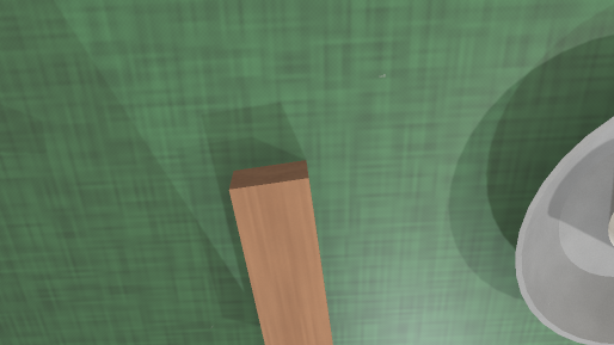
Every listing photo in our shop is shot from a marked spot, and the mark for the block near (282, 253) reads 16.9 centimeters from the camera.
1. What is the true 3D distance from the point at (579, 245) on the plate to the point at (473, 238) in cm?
4.5 centimeters.
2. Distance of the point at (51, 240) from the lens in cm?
18.1 centimeters.
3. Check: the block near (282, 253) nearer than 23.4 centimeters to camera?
Yes.
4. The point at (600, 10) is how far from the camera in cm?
15.7 centimeters.
